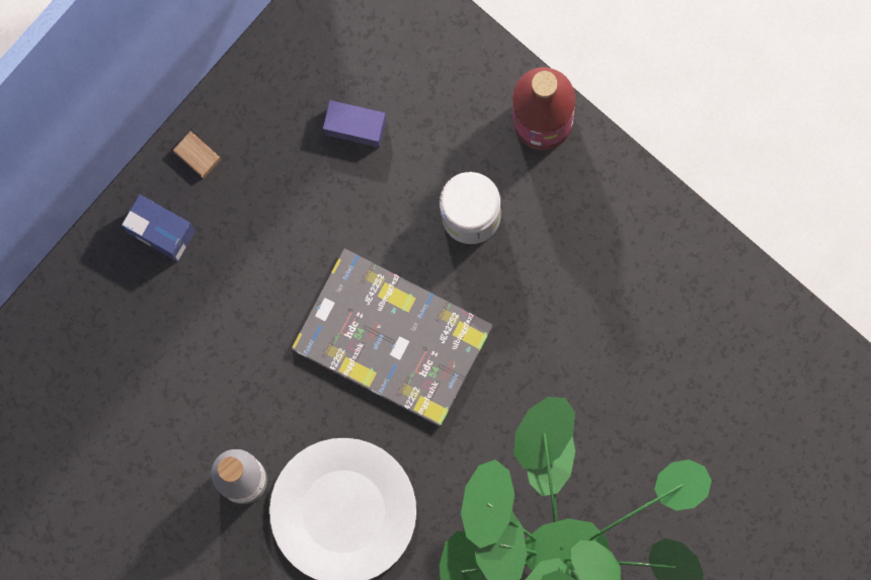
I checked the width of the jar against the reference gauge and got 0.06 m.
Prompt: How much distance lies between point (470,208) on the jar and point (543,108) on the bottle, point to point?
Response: approximately 0.14 m

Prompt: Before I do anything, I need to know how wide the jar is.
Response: 0.06 m

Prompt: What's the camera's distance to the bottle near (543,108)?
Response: approximately 4.13 m

